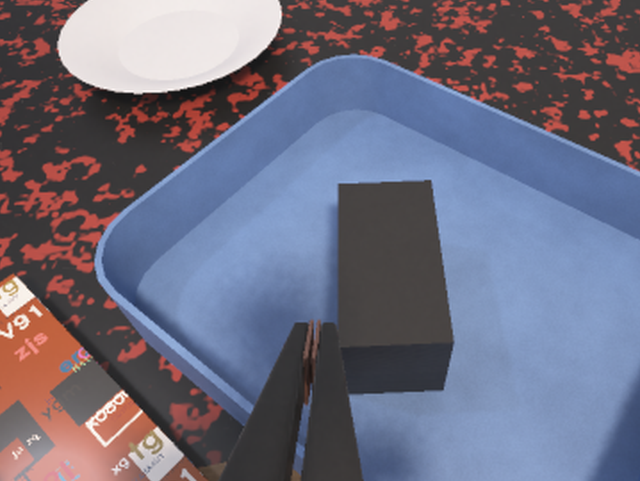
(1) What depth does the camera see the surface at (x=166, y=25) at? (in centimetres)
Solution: 40 centimetres
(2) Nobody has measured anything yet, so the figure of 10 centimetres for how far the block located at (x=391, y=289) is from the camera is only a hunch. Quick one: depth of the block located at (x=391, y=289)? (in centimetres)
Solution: 20 centimetres
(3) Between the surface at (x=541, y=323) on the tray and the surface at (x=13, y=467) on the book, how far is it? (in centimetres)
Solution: 21 centimetres
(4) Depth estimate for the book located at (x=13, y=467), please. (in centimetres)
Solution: 21 centimetres
